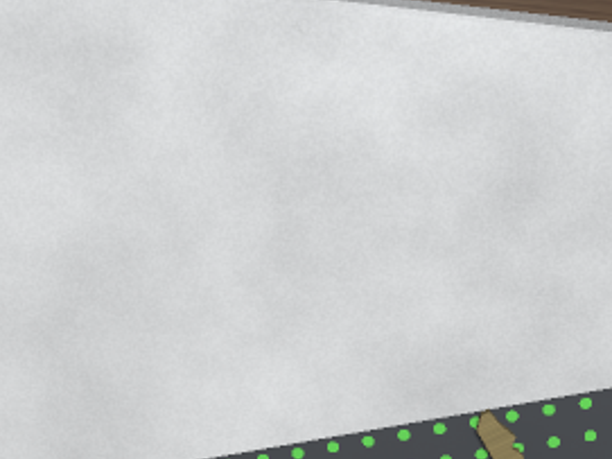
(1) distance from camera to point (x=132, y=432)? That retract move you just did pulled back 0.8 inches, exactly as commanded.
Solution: 10 inches
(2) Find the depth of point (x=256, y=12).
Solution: 8.9 inches
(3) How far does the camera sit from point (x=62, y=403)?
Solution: 9.9 inches
